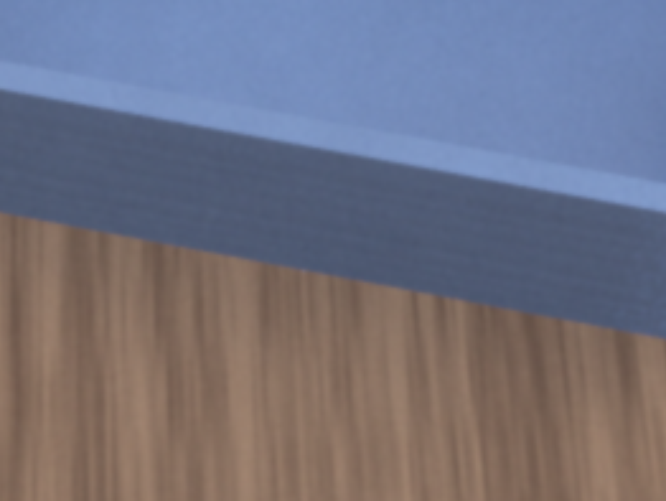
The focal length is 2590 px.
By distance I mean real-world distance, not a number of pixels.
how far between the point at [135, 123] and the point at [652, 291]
6.5 cm.
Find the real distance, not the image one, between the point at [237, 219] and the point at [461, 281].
2.8 cm.
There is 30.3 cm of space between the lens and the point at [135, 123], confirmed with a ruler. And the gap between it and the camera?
30.3 cm.
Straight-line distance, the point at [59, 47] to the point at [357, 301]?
5.3 cm.
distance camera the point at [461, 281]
31.9 cm.
